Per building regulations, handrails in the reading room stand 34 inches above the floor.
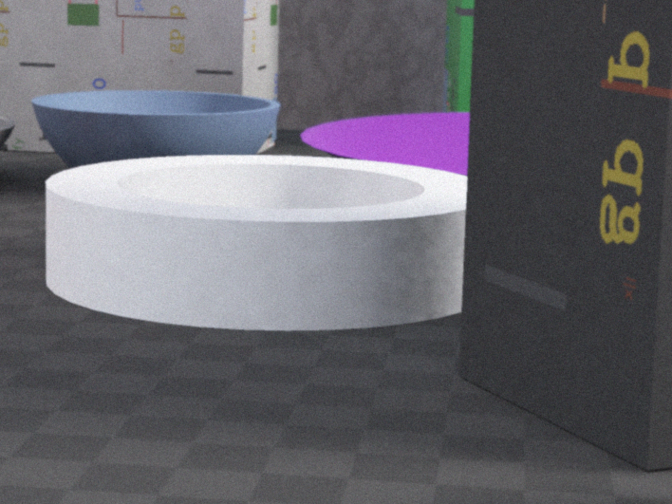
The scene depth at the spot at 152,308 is 15 inches.
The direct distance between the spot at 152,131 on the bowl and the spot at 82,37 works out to 5 inches.
